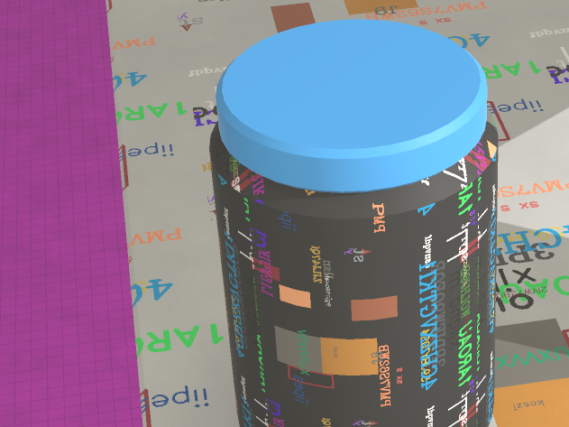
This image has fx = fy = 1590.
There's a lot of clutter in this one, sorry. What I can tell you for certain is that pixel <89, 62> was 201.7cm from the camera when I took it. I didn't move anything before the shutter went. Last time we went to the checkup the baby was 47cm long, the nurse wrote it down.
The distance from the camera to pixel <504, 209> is 49.1cm.
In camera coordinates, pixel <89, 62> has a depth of 201.7cm.
